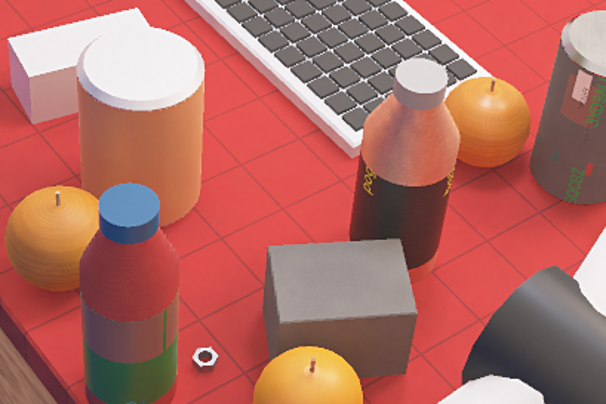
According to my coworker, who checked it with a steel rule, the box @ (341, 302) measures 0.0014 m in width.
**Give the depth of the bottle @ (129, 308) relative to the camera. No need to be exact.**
0.76 m.

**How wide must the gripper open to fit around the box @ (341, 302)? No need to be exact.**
Roughly 0.09 m. The 0.0014 m figure must have the wrong number or unit.

